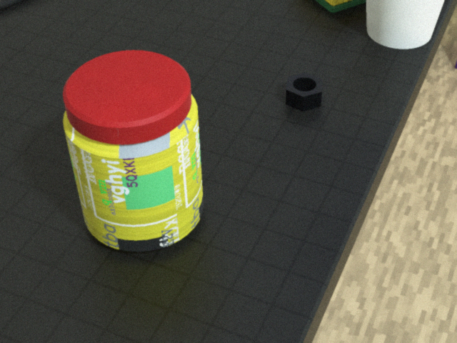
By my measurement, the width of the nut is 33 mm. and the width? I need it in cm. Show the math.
Actual span ≈ 3.3 cm (from the question)
No estimate is needed, so the answer is 3.3 cm.
